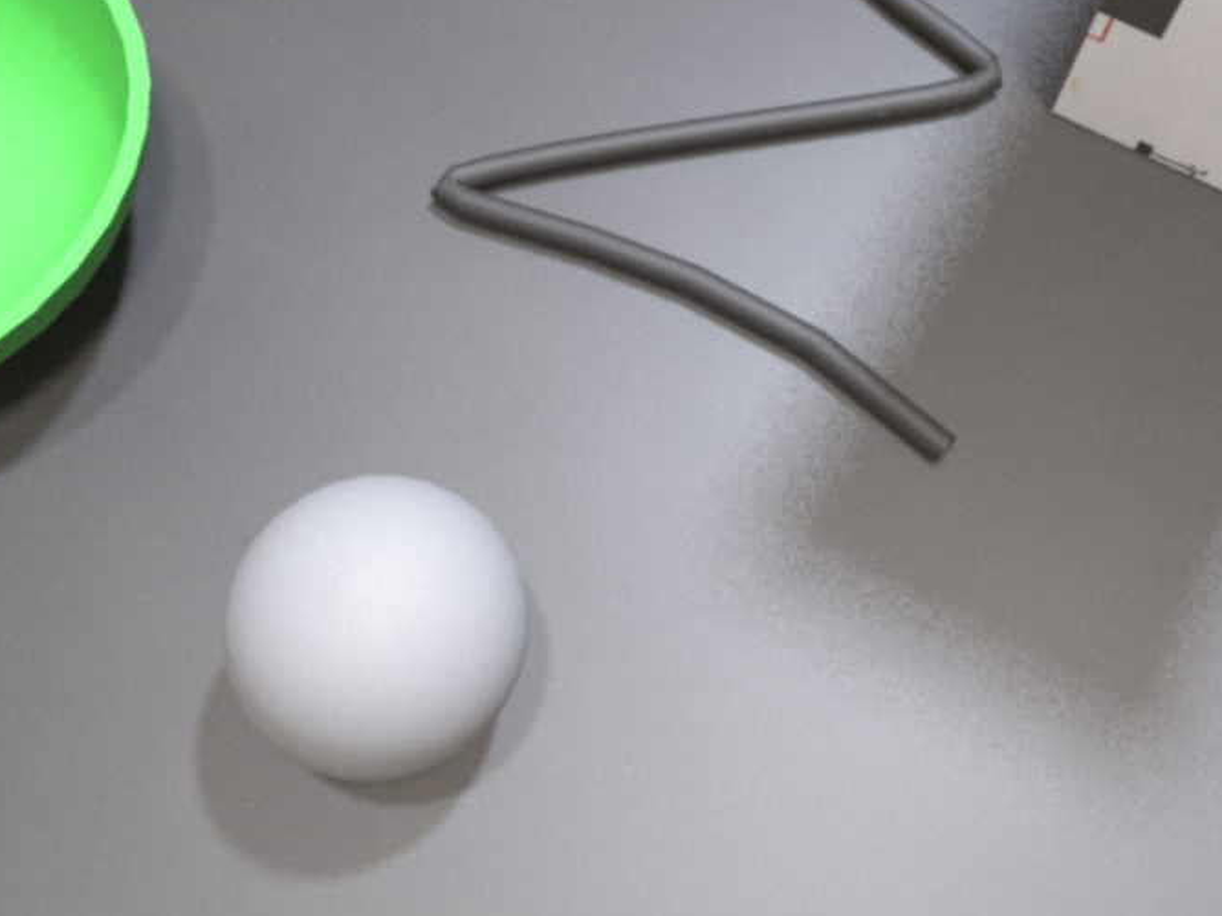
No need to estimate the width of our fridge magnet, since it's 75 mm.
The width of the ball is 41 mm.
